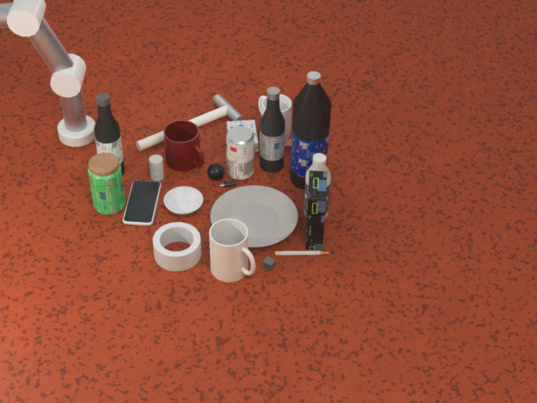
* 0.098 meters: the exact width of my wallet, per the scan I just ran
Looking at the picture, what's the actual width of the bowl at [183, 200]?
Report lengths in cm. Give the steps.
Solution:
Depth ≈ 230.9 cm
Opposite edges: (164, 200), (202, 200)
Apparent span = 202 - 164 = 38 px
Focal length ≈ 980 px
Actual span = depth * apparent span / focal length = 230.9 * 38 / 980 = 9.0 cm
